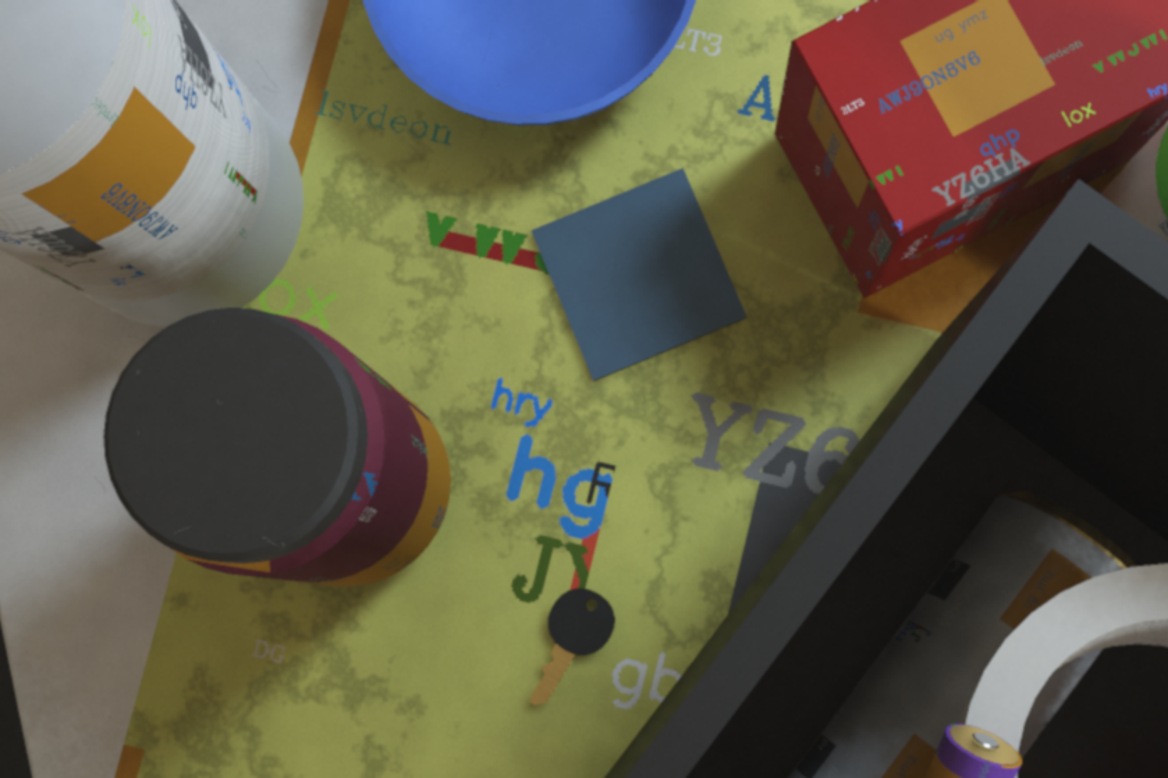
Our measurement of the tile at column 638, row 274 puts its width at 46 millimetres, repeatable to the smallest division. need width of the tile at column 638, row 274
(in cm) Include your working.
Physical size = 4.6 cm, as given
So the width is 4.6 cm.
